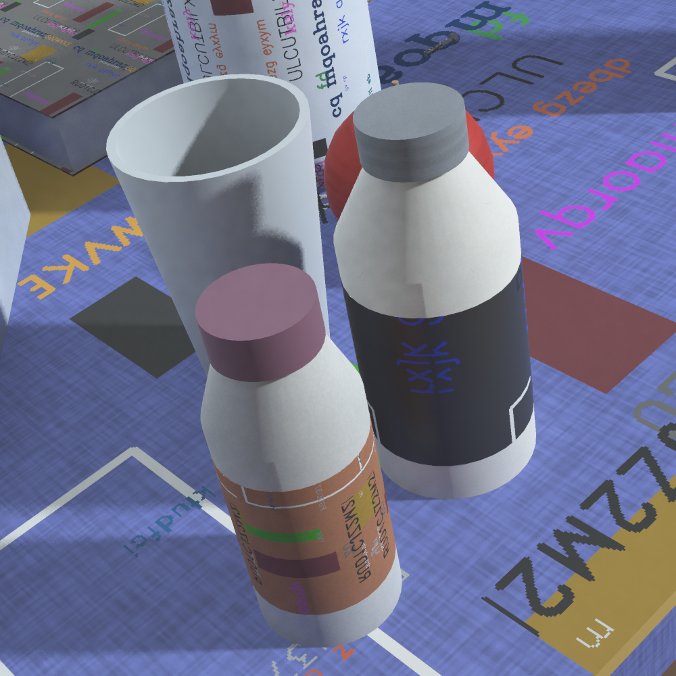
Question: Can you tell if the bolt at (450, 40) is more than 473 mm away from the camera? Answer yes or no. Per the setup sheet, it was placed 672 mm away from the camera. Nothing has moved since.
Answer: Yes.

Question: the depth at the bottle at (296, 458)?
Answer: 327 mm.

